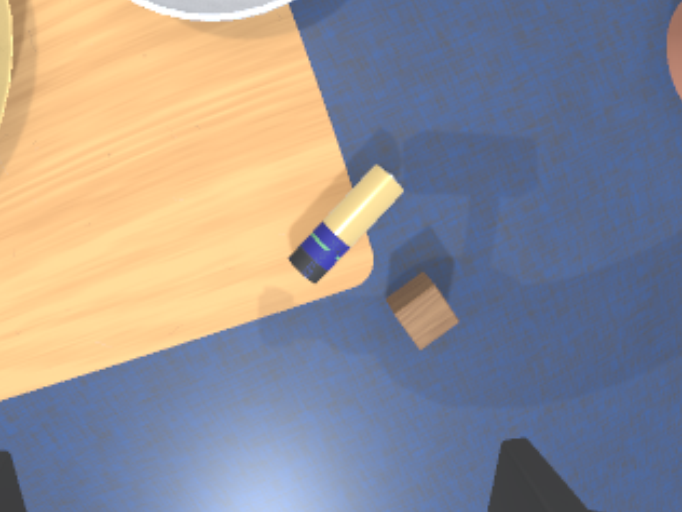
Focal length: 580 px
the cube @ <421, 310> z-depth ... 12.3 inches
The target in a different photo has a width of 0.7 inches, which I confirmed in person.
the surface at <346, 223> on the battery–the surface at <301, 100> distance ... 2.8 inches
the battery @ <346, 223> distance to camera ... 11.9 inches
